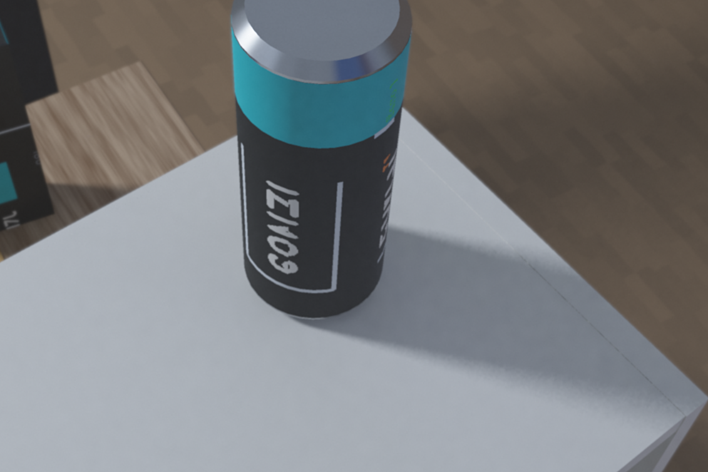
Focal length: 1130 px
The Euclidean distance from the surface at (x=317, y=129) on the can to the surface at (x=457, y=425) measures 12.8 cm.
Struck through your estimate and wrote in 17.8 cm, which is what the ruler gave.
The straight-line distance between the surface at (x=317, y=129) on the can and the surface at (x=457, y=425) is 17.8 cm.
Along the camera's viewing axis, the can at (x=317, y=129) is 46 cm out.
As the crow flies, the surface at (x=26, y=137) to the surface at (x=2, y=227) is 13.9 cm.
